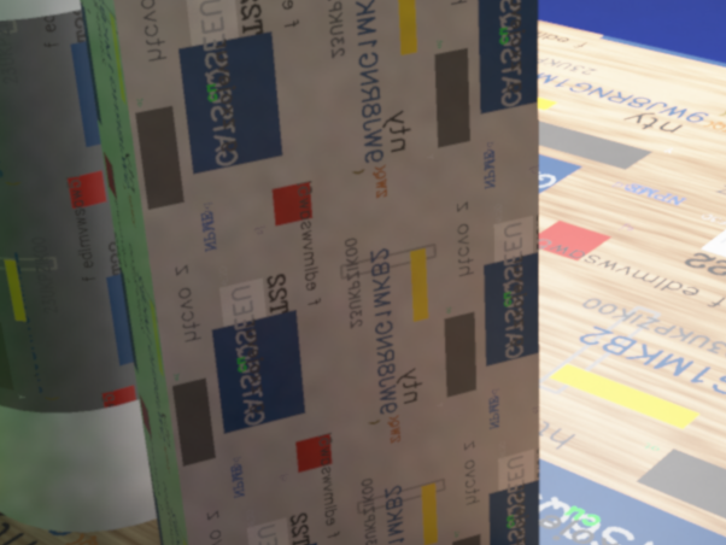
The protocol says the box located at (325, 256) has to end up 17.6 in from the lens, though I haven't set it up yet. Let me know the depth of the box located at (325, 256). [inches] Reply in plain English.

The camera is separated from the box located at (325, 256) by 14.5 in.

